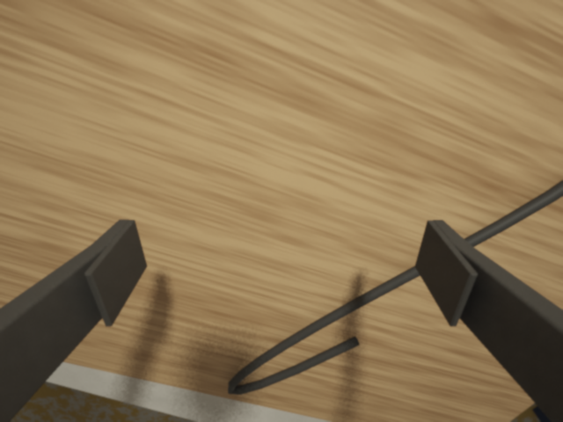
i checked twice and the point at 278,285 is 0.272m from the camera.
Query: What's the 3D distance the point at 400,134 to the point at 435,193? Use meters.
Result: ~0.056m
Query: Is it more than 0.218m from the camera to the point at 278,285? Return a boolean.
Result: True
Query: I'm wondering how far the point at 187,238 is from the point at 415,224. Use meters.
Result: ~0.182m
